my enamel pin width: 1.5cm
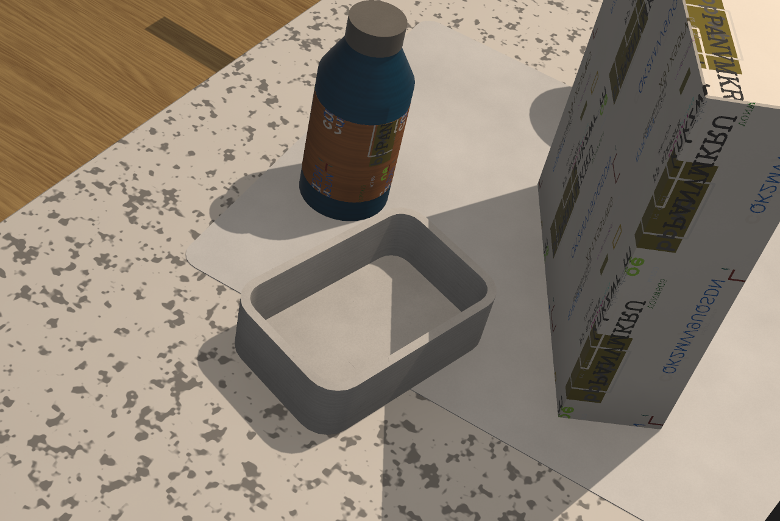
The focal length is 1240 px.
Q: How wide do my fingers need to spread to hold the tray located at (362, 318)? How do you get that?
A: Distance ≈ 62.0 cm
Edges: (319, 244), (410, 388)
Size in the image = √((410 − 319)² + (388 − 244)²) = 170 px
Actual size = distance × size in the image / focal length = 62.0 × 170 / 1240 = 8.5 cm
